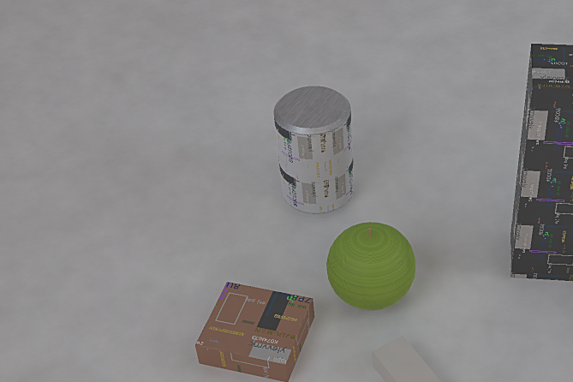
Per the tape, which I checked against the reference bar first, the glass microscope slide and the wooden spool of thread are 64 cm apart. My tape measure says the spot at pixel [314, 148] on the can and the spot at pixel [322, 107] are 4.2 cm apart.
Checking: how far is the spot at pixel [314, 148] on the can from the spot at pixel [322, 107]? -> No need to estimate: it's 4.2 cm.
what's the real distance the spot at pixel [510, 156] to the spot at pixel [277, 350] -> Straight line: 36.3 cm.
